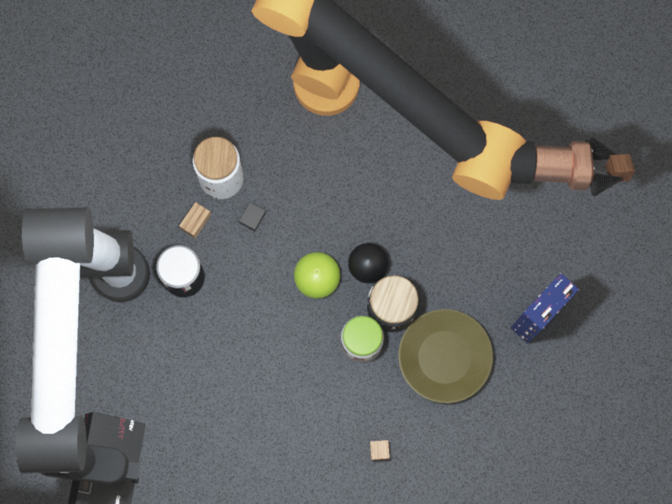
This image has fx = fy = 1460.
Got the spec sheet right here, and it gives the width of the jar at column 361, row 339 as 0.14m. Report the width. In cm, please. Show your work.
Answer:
Actual span = 14.0 cm (from the question)
No estimate is needed, so the answer is 14.0 cm.
